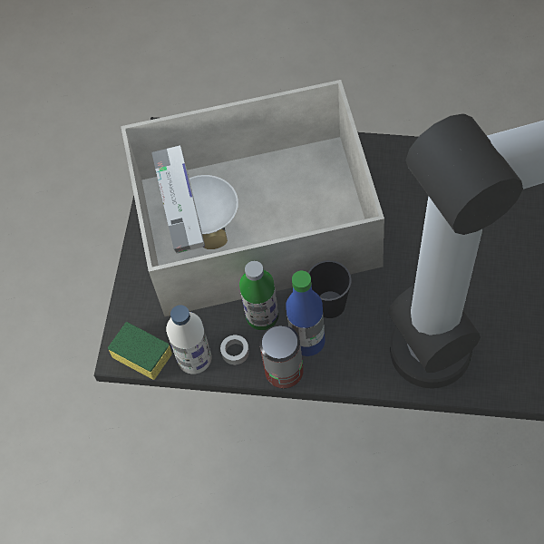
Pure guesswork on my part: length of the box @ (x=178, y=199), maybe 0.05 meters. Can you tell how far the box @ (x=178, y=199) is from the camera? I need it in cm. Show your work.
Actual span ≈ 18.4 cm
Endpoints: (166, 149), (190, 250)
Span in pixels = sqrt((190 - 166)^2 + (250 - 149)^2) = 104 px
Focal length ≈ 1130 px
Distance = focal length * actual span / span in pixels = 1130 * 18.4 / 104 = 199.9 cm
